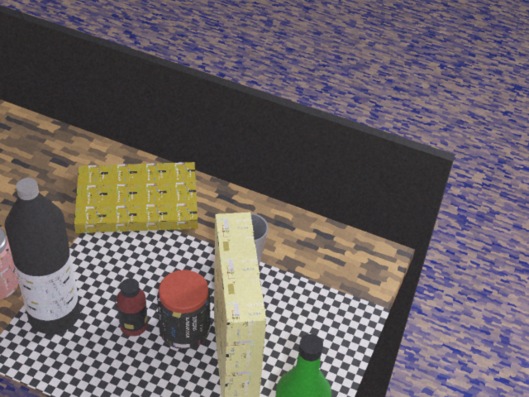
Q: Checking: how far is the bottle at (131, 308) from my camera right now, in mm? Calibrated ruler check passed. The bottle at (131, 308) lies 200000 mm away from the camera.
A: That 200000 mm doesn't fit this picture. I'd estimate 1384 mm.
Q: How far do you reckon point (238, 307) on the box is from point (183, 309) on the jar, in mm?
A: 210 mm
